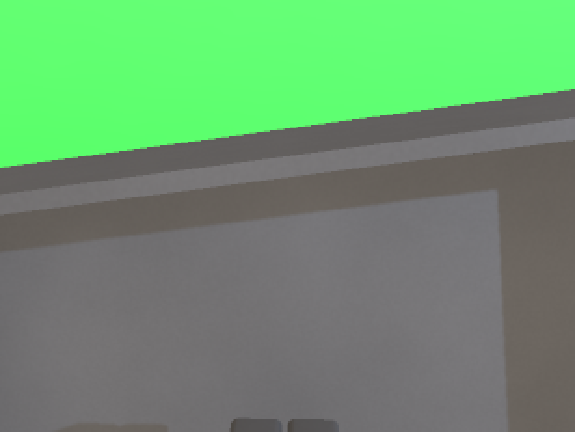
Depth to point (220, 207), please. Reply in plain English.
It's about 11.9 cm away.

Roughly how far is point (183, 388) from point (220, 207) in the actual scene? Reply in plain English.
Just about 4.2 cm.

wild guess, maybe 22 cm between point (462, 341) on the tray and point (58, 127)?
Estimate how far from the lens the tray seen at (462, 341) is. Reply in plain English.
Roughly 12.5 cm from the viewpoint.

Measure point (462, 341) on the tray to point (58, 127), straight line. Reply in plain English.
About 9.4 cm, straight-line.

